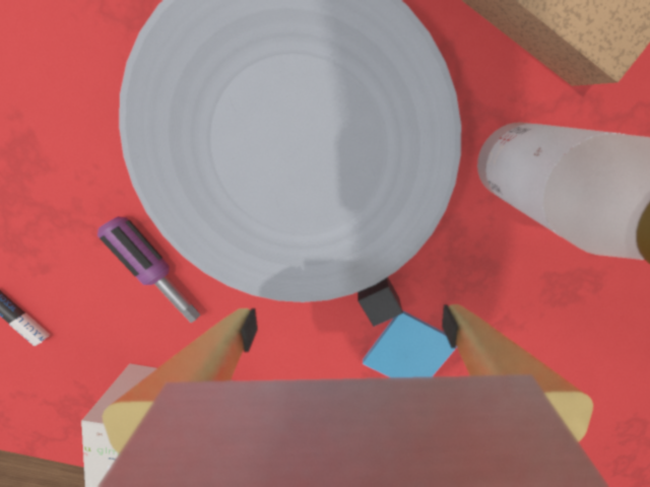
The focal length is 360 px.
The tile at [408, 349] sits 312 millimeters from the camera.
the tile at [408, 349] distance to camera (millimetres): 312
